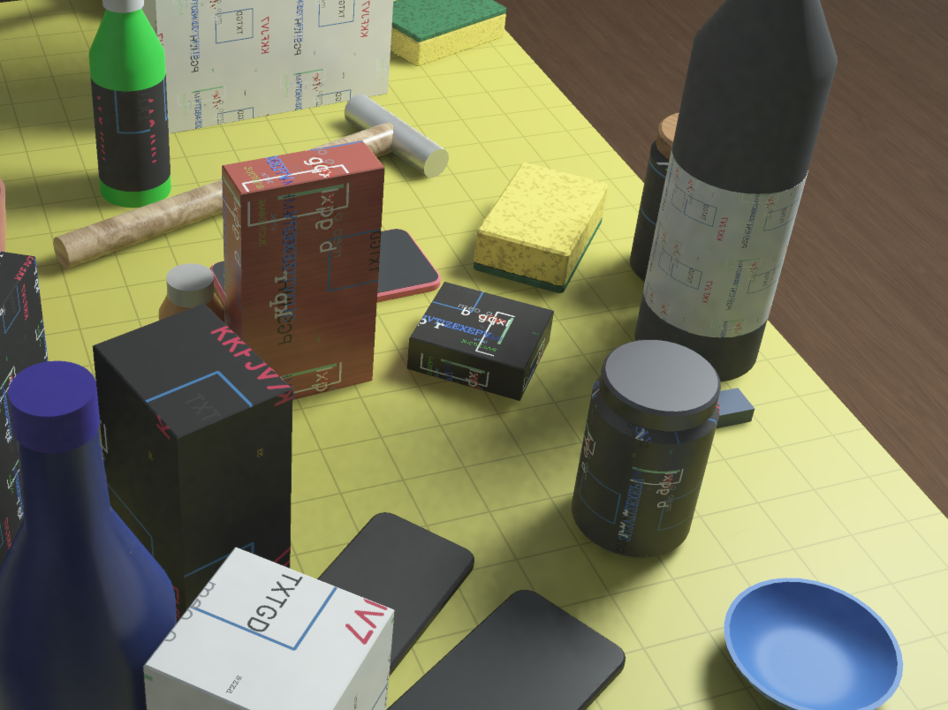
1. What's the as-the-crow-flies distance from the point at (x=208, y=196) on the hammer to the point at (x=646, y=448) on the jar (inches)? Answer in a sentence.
Measured in 3D, the distance from the point at (x=208, y=196) on the hammer to the point at (x=646, y=448) on the jar is 17.8 in.
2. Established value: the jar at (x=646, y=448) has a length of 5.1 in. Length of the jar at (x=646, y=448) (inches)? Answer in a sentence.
The span of the jar at (x=646, y=448) along its longest direction is 5.1 in.
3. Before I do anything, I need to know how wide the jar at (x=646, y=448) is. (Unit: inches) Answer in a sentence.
The jar at (x=646, y=448) has a width of 2.8 in.
